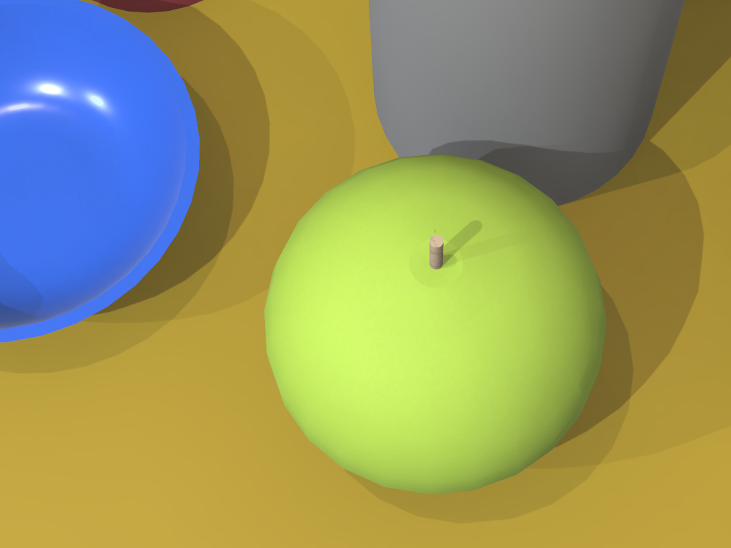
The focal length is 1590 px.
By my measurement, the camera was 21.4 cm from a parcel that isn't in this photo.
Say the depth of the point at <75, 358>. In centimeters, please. The point at <75, 358> sits 35.6 cm from the camera.
